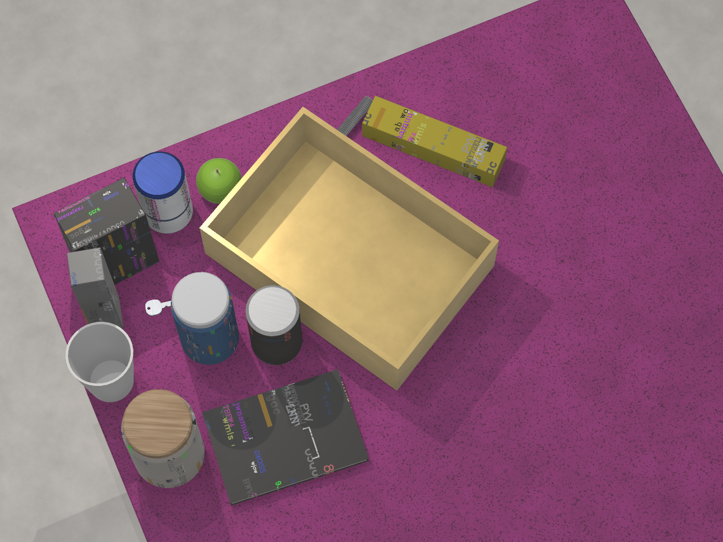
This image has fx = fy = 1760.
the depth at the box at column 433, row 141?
233 cm
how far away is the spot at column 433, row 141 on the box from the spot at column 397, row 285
20 cm
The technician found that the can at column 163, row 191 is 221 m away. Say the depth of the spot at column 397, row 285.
229 cm
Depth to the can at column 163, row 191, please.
Roughly 221 cm. The 221 m figure must have the wrong number or unit.
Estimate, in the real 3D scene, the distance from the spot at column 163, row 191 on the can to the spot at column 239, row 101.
103 cm
